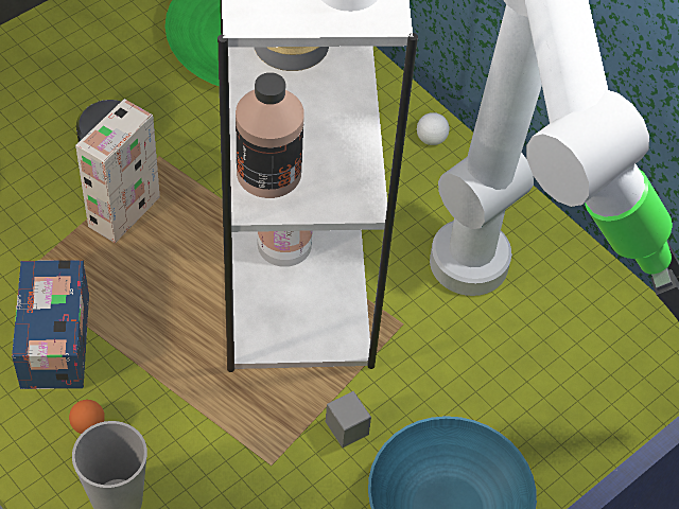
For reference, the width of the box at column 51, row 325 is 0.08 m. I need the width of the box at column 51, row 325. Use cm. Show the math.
Physical size = 8.0 cm (your figure)
Answer: 8.0 cm
